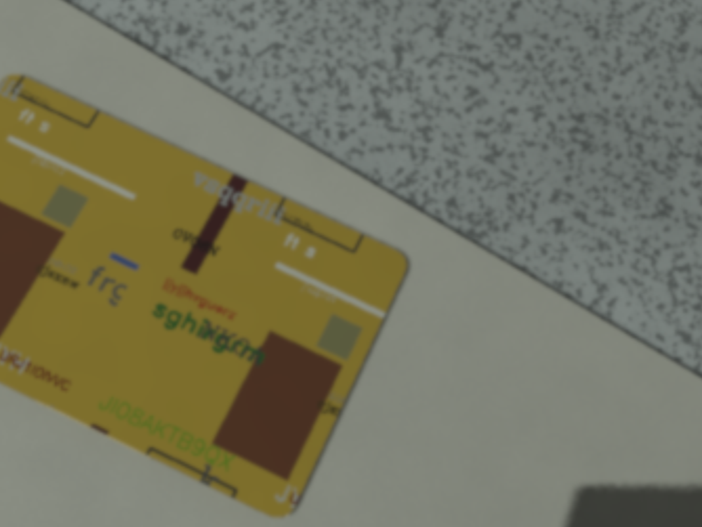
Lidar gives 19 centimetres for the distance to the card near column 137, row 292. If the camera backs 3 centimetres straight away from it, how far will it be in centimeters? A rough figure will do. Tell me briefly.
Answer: Going by the figure you gave, it's 22 centimetres.
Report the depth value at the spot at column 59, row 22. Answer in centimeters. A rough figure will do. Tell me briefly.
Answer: That's 21 centimetres.
